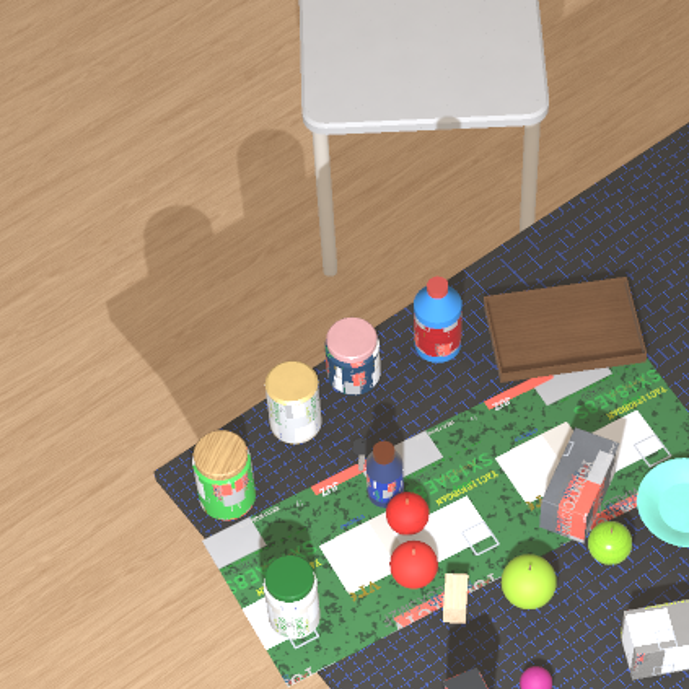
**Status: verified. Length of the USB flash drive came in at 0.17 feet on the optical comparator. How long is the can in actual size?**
Along its longest axis, the can measures 0.4 feet.

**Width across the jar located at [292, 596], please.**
The physical width of the jar located at [292, 596] comes out to 0.2 feet.

